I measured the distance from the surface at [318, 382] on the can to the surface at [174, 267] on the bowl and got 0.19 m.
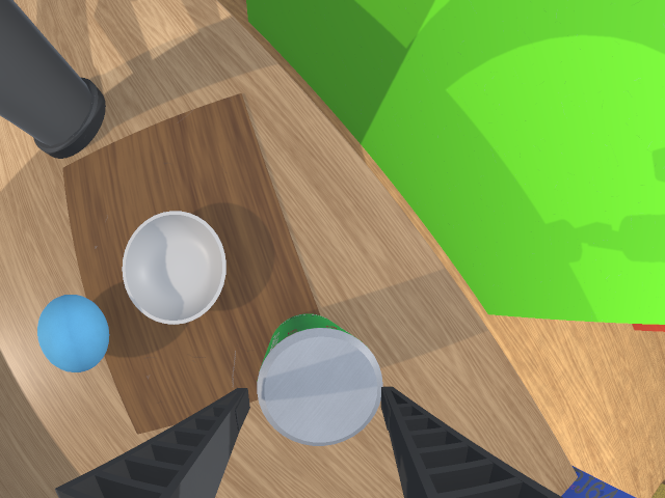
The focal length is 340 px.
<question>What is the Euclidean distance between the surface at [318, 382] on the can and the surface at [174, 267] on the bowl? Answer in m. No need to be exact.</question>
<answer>0.19 m</answer>
